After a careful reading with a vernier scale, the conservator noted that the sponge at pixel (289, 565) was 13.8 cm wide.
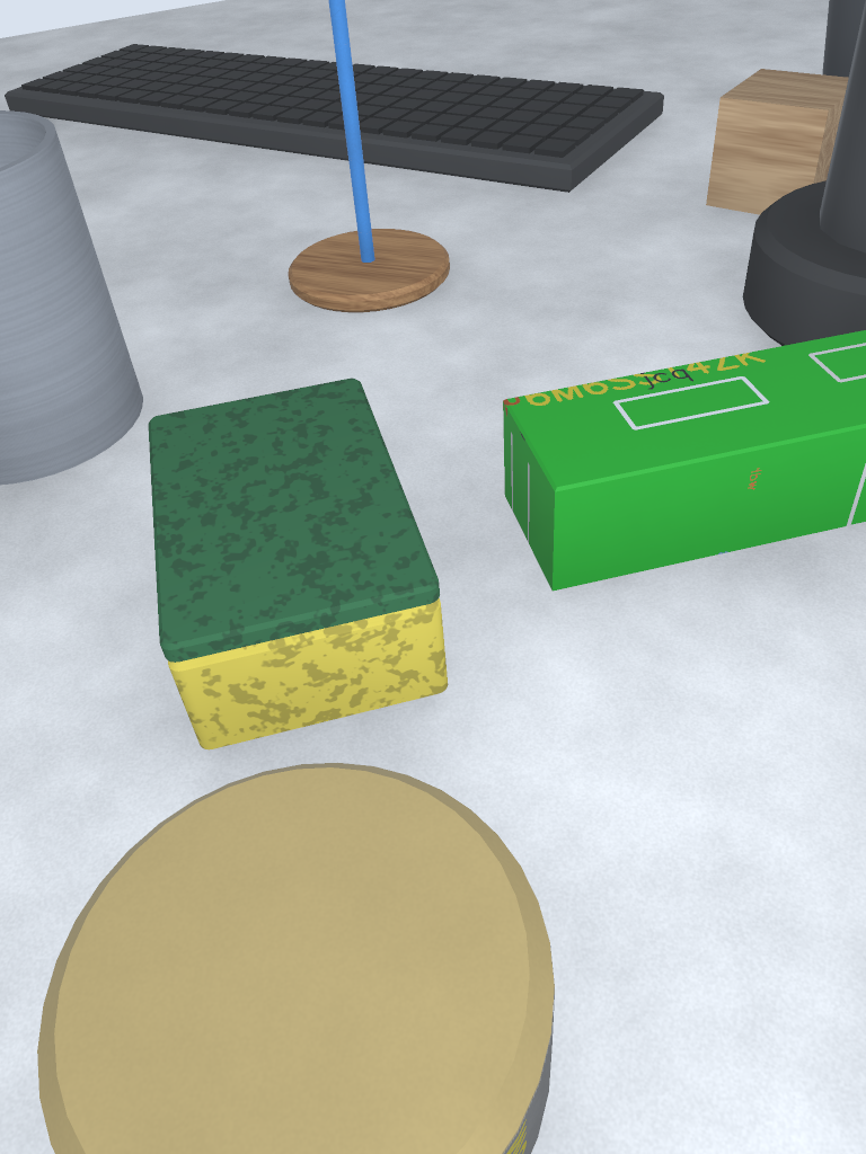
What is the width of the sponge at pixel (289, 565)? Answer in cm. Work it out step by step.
Actual size = 13.8 cm (from the question)
No estimate is needed, so the answer is 13.8 cm.
